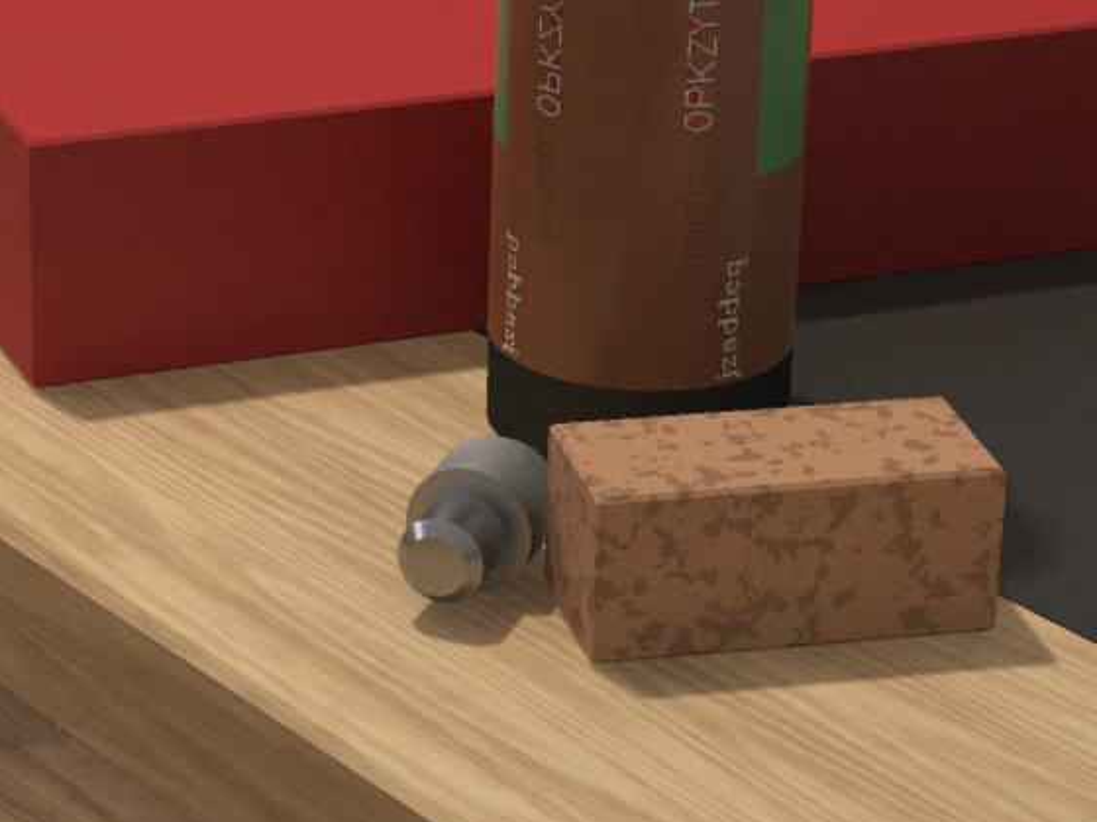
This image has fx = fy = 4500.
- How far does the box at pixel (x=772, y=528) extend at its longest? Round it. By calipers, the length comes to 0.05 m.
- 0.05 m
